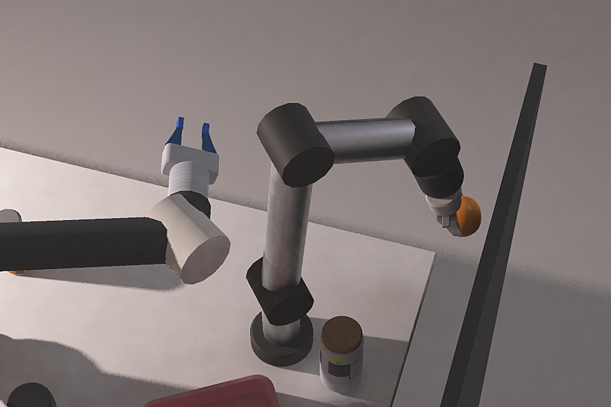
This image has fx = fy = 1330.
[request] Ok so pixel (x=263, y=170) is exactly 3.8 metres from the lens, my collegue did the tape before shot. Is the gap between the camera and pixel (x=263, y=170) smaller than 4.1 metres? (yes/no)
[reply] Yes.
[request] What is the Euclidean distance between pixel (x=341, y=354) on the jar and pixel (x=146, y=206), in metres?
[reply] 0.6
